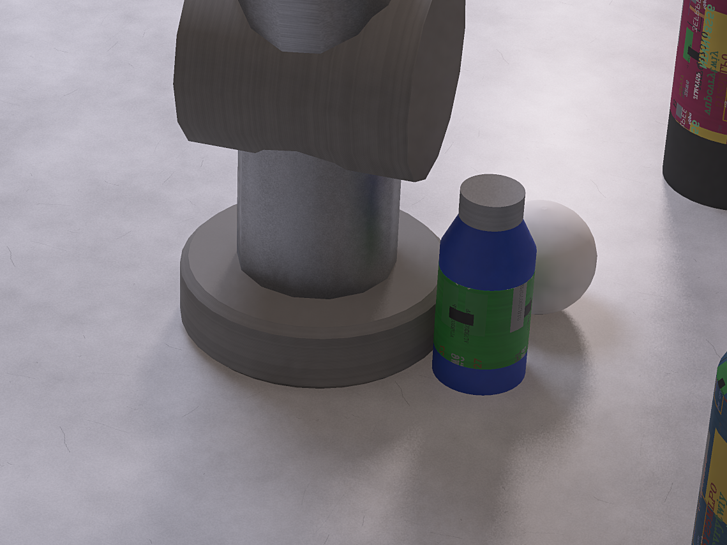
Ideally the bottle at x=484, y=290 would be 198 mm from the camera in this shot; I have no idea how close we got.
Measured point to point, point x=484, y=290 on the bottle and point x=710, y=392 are 127 mm apart.
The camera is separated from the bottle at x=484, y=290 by 1054 mm.
